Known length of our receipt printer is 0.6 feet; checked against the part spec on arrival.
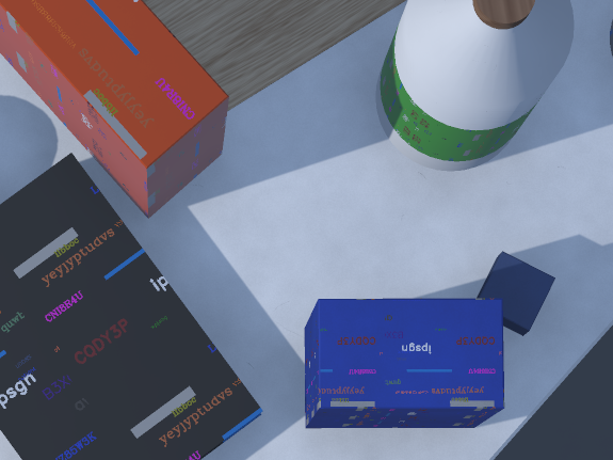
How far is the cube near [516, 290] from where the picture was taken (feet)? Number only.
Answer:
6.1
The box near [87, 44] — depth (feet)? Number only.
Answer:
5.5
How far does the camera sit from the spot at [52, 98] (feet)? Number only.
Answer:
6
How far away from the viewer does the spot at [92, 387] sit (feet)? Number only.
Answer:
6
